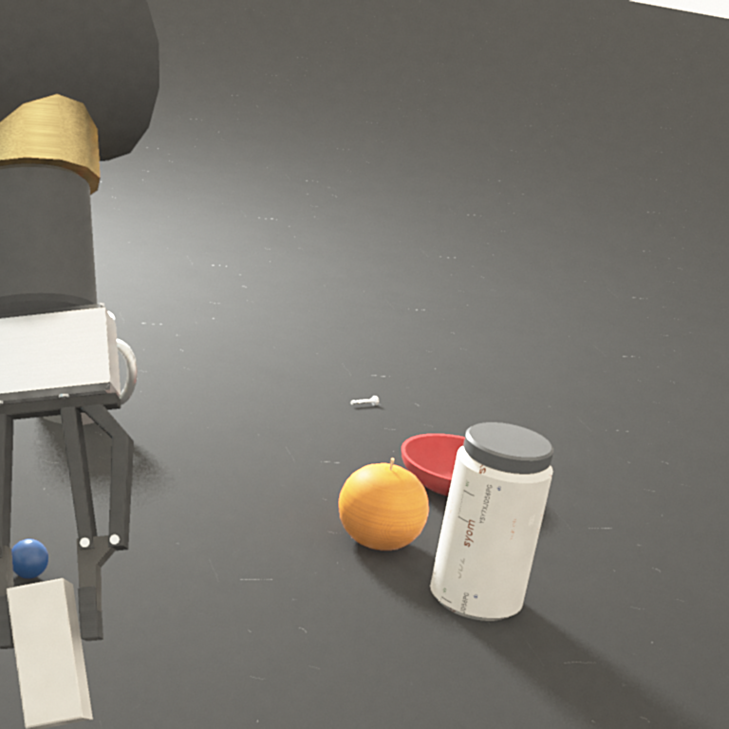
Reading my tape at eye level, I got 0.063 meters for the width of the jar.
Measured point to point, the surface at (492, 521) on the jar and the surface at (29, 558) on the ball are 0.307 meters apart.
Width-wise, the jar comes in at 0.063 meters.
